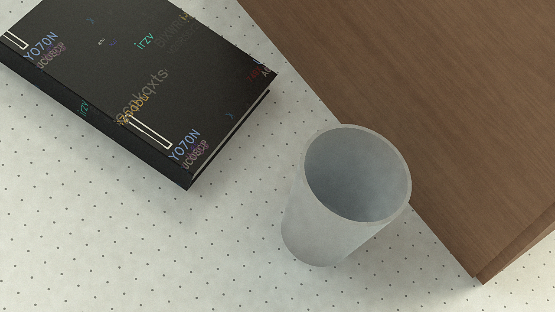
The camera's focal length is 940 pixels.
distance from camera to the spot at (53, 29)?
27.6 inches
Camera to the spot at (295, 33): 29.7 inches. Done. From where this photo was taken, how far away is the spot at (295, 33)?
29.7 inches
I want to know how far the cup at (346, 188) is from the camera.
27.3 inches
